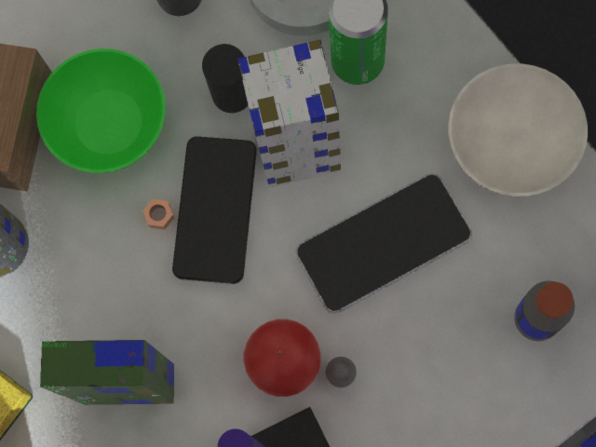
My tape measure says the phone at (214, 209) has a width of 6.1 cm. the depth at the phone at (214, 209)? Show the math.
True size = 6.1 cm (given)
Edge pixels: (179, 206), (250, 213)
Size in the image = √((250 − 179)² + (213 − 206)²) = 71 px
Focal length ≈ 1260 px
Distance = focal length × true size ÷ size in the image = 1260 × 6.1 ÷ 71 = 108.3 cm
